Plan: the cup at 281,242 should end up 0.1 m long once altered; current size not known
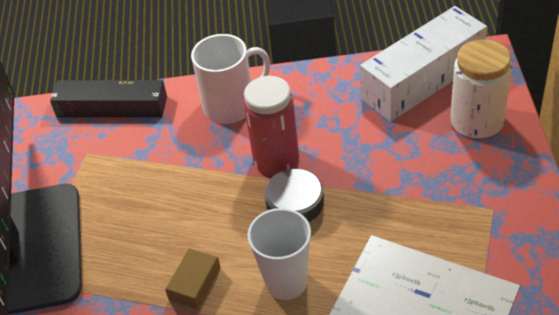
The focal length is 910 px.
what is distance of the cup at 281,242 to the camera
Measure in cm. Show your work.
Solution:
True span ~ 12.5 cm
Edges: (279, 208), (279, 298)
Span in the image = 298 - 208 = 90 px
Distance = focal length * true span / span in the image = 910 * 12.5 / 90 = 126.4 cm
